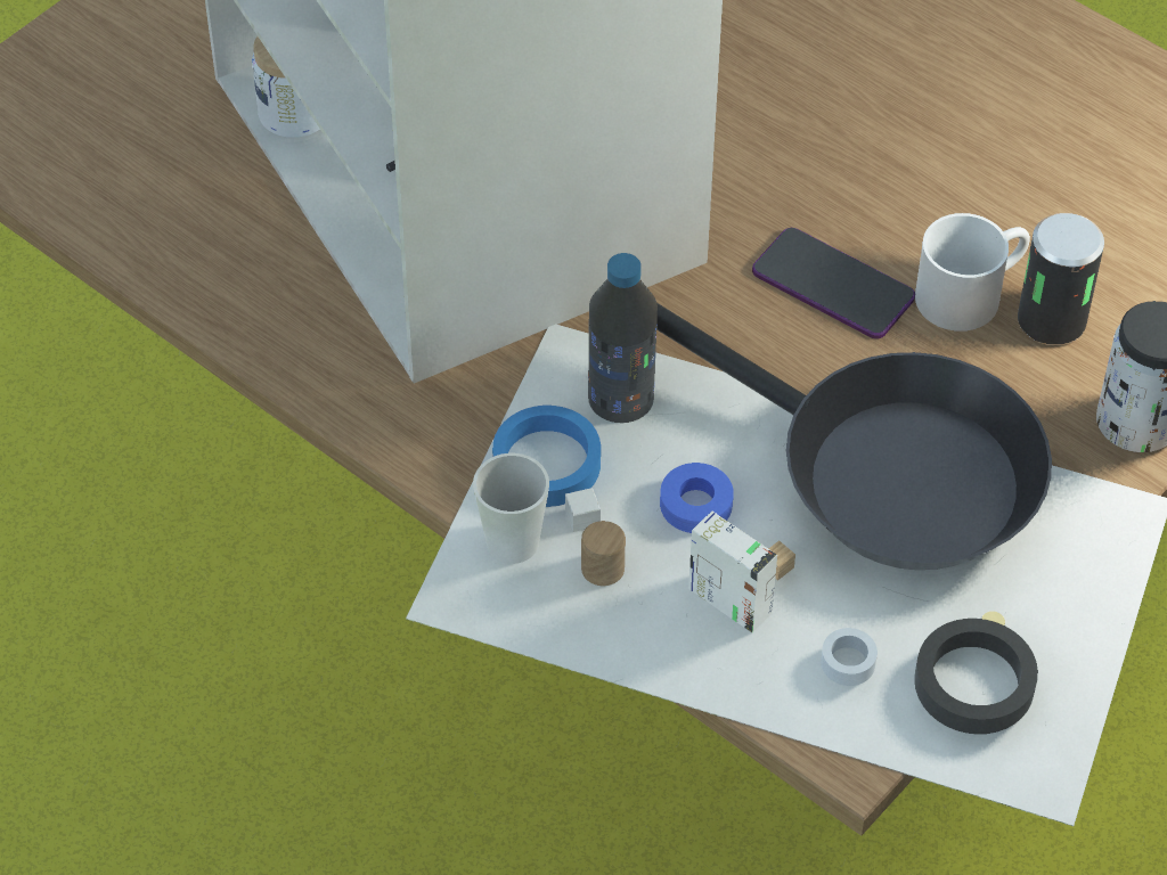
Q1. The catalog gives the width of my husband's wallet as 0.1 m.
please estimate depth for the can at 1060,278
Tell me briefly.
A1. The z-distance from the camera to the can at 1060,278 is 2.66 m.

